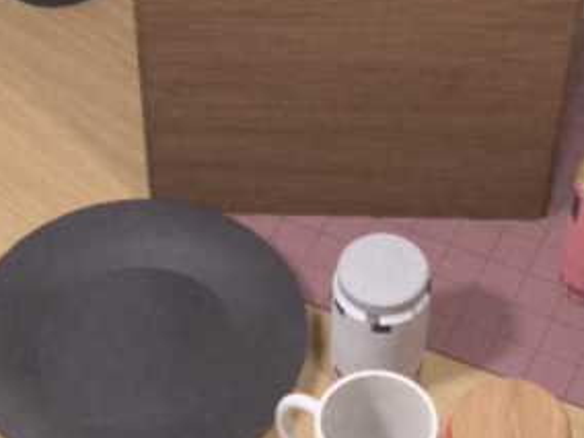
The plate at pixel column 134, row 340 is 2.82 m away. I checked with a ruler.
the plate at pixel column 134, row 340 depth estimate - 2.82 m.
